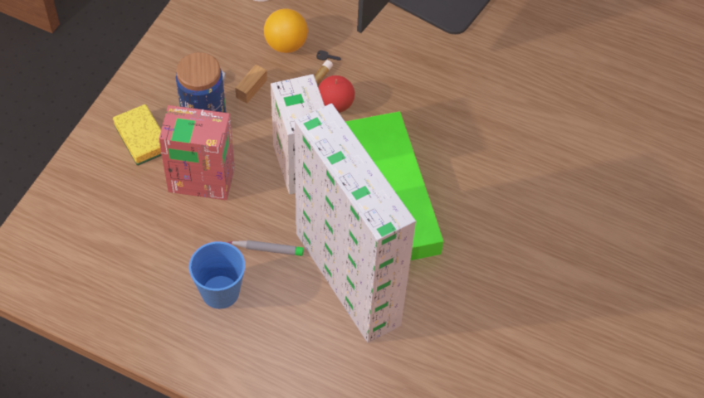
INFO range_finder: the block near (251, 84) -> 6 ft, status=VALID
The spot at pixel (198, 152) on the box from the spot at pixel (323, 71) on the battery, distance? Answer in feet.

1 ft

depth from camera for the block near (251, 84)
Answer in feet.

6 ft

